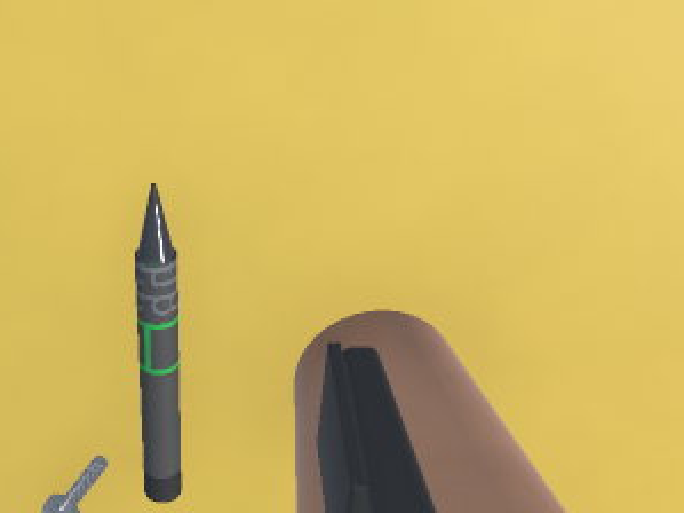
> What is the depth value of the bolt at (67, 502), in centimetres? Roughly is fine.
It's 35 cm away.
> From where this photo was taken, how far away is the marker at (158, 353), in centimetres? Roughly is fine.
Depth: 31 cm.
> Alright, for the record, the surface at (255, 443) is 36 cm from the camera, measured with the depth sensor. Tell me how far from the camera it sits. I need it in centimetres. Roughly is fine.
Based on your figure, 36 cm.
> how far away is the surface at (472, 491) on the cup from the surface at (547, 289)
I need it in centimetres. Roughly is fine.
I get 12 cm.
